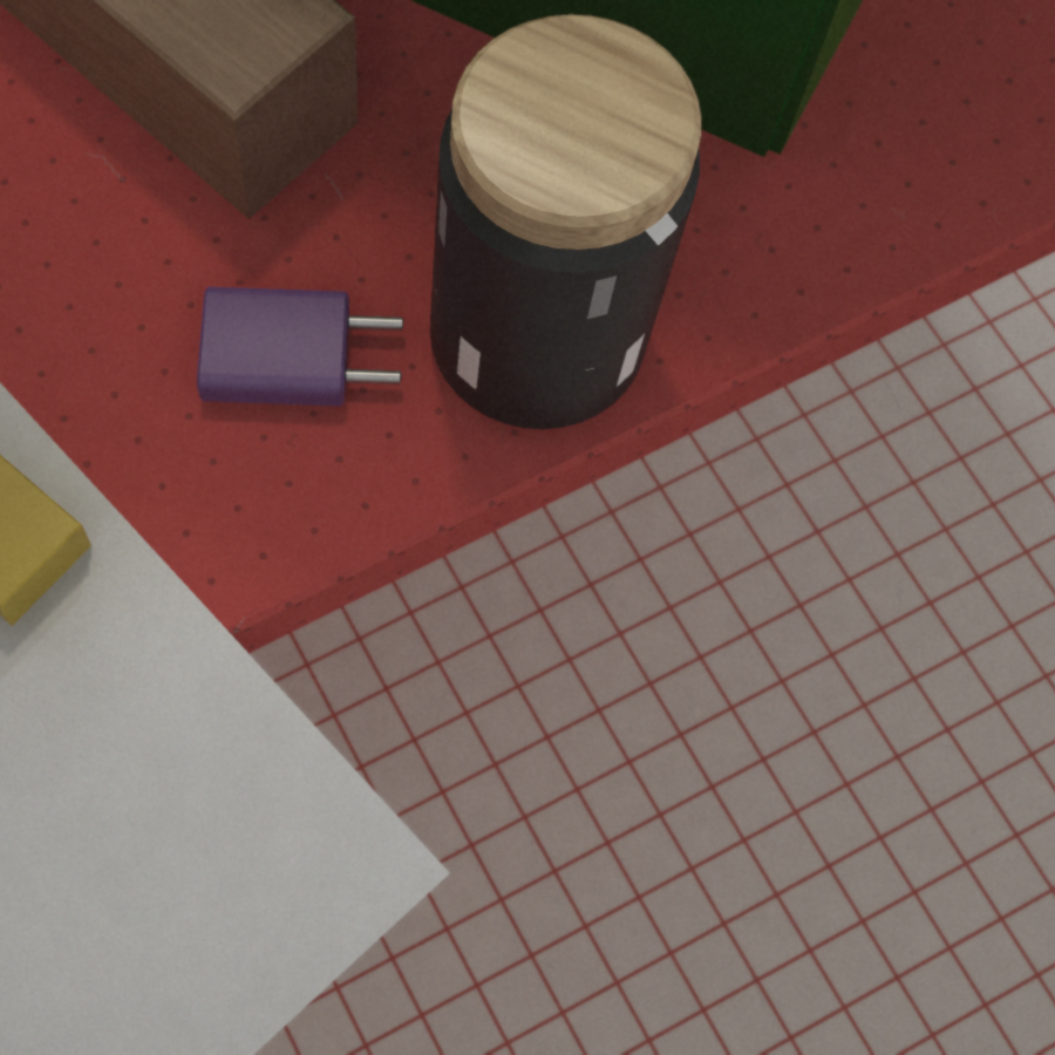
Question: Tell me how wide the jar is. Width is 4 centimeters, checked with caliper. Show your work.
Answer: True span: about 4.0 cm (given)
So the width is 4.0 cm.
